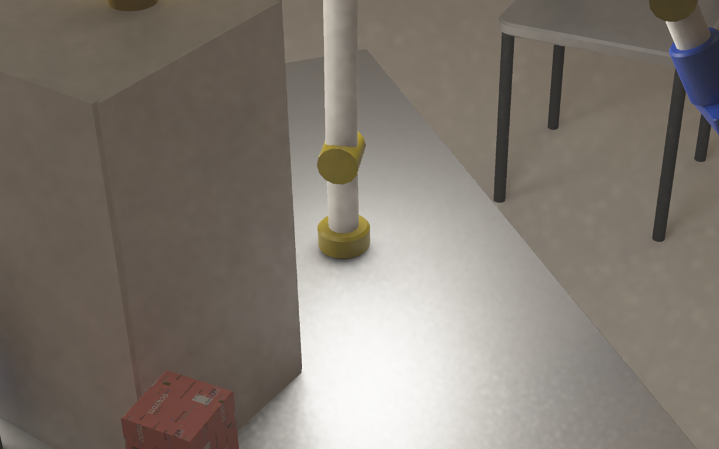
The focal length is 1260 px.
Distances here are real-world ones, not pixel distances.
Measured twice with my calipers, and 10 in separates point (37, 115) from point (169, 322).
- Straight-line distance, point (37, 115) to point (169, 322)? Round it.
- 10 in.
